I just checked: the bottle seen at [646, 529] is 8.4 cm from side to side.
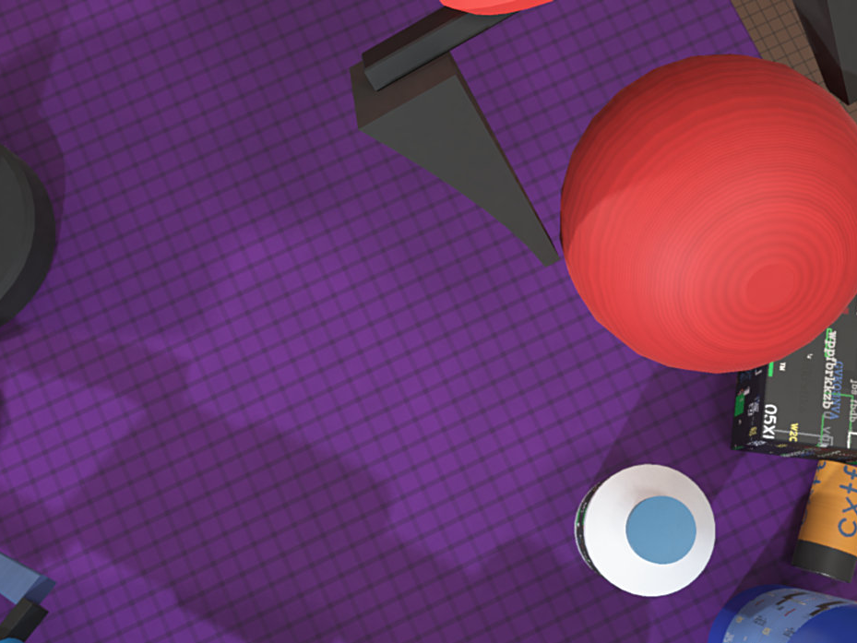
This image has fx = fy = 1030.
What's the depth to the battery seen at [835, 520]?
73.7 cm.

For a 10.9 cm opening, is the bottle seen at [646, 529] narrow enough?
Yes.

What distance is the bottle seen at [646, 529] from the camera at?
The depth is 59.9 cm.

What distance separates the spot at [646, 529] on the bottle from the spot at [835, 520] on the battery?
Straight line: 20.6 cm.

